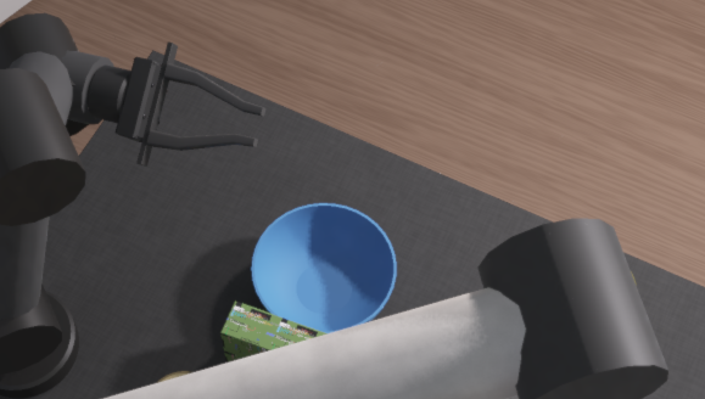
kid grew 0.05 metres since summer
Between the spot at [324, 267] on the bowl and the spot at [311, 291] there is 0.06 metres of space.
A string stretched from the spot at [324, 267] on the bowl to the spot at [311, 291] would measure 0.06 metres.
